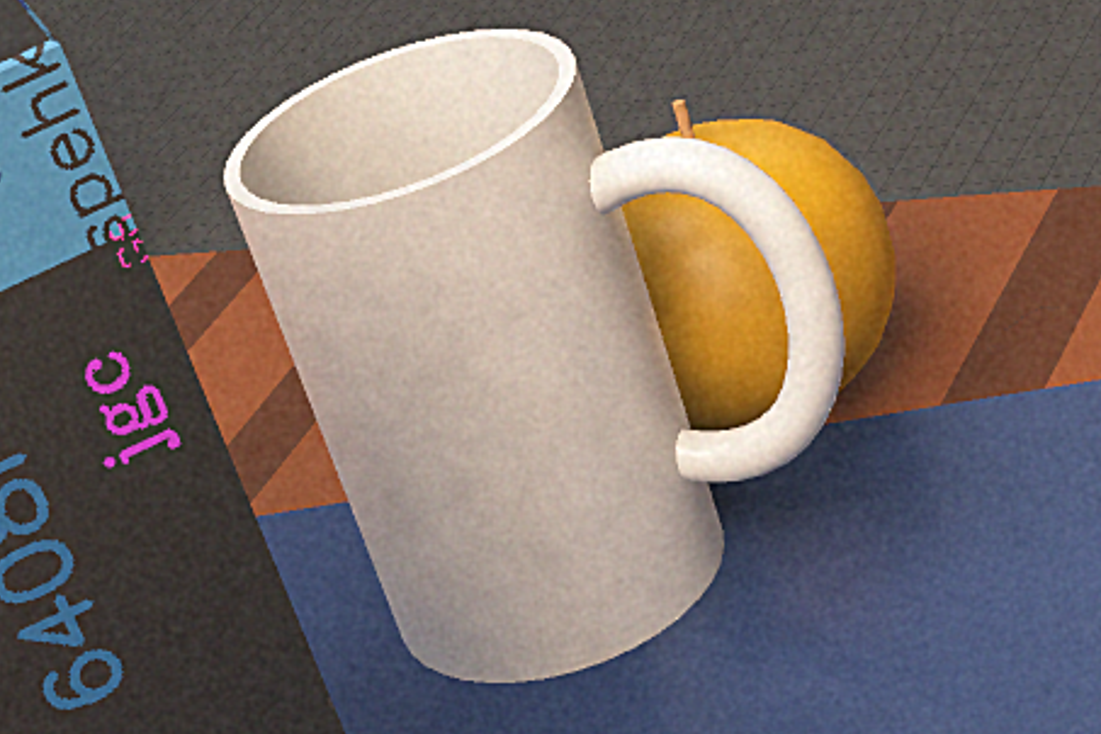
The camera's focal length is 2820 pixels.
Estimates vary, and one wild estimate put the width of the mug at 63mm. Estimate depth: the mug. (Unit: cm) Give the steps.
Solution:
Real size: about 9.8 cm
Edge pixels: (319, 425), (812, 232)
Size in the image = sqrt((812 - 319)^2 + (425 - 232)^2) = 529 px
Distance = focal length * real size / size in the image = 2820 * 9.8 / 529 = 52.2 cm
